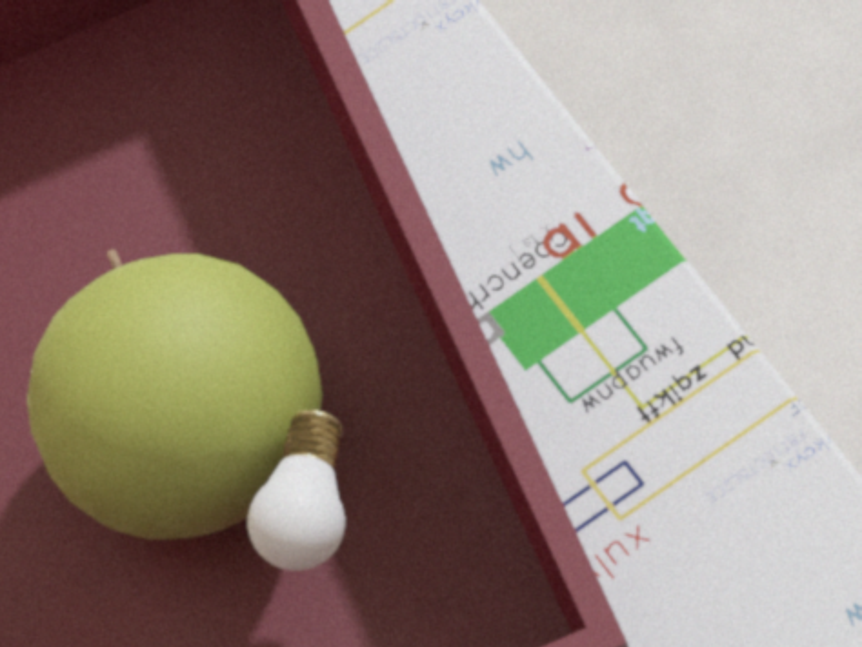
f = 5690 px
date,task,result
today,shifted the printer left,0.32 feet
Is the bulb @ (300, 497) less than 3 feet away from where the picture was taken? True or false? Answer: False.
